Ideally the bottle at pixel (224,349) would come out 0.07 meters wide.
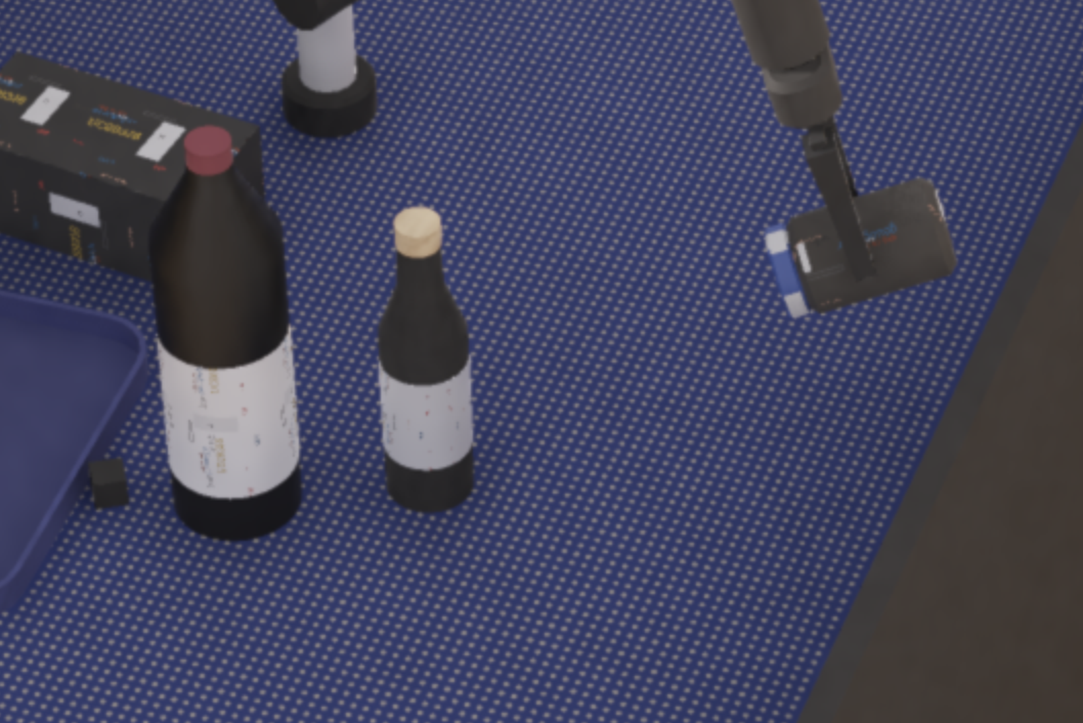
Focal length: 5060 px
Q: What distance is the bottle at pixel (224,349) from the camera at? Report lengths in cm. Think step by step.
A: Real size ≈ 8.6 cm
Edge pixels: (159, 338), (290, 328)
Size in pixels = √((290 - 159)² + (338 - 328)²) = 131 px
Depth = focal length · real size / size in pixels = 5060 · 8.6 / 131 = 332.2 cm
